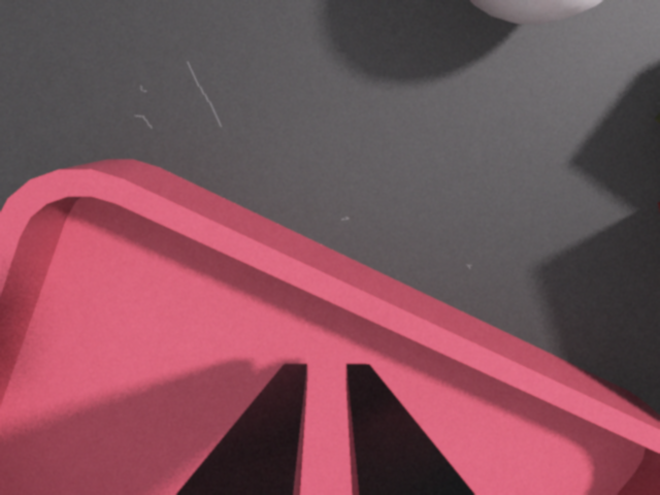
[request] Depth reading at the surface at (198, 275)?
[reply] 133 mm or so.
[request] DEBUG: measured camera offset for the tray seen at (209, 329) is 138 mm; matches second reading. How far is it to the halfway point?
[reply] Going by the figure you gave, it's 69 mm.
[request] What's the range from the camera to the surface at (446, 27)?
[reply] It's 118 mm away.
